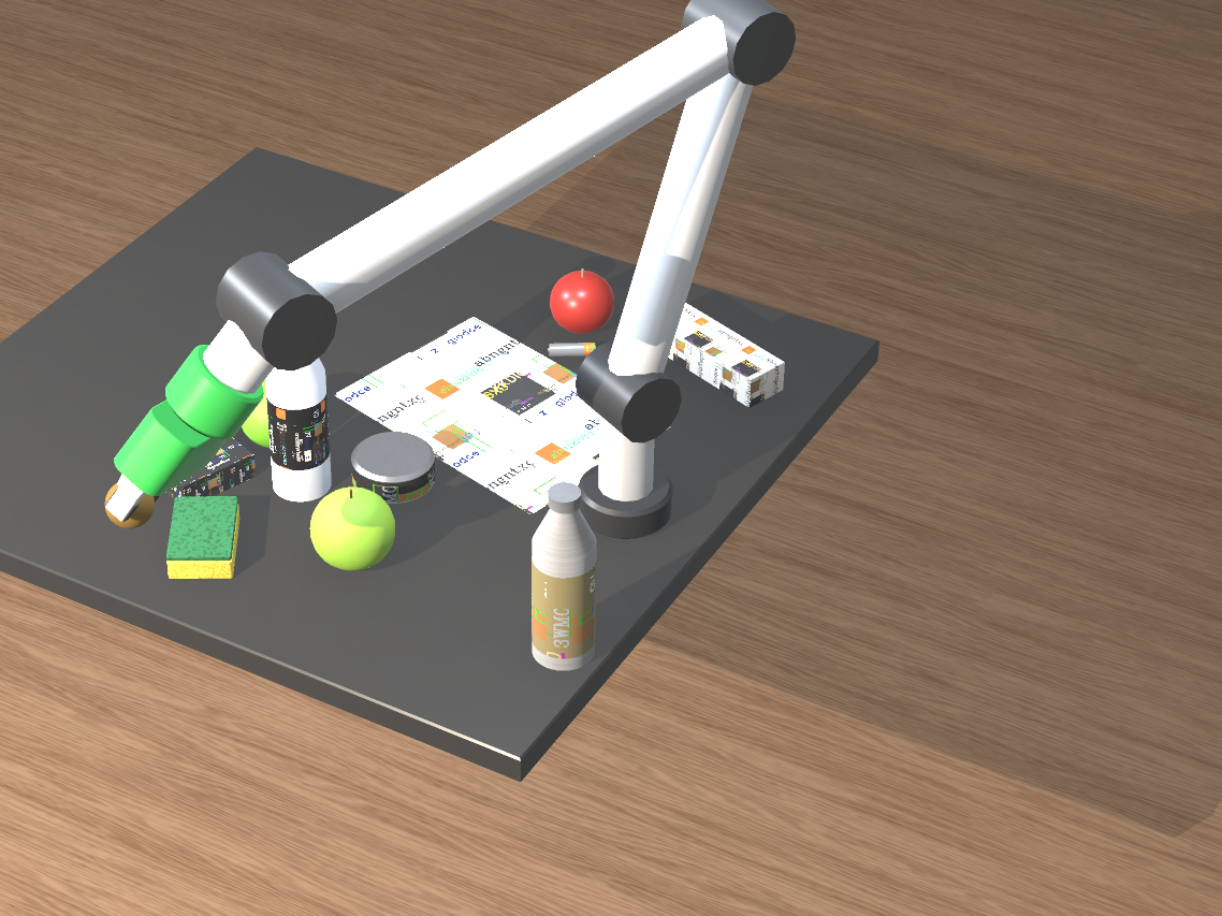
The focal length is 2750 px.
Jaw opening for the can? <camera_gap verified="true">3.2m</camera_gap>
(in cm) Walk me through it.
Distance from the camera: about 320.0 cm, as given
Edge pixels: (351, 468), (434, 468)
Size in the image = 434 - 351 = 83 px
True size = distance from the camera * size in the image / focal length = 320.0 * 83 / 2750 = 9.7 cm
